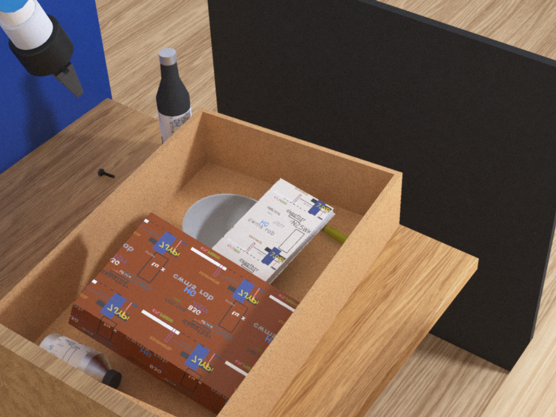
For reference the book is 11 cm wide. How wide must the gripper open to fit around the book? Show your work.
True size: about 11.0 cm, as given
No estimate is needed, so the answer is 11.0 cm.
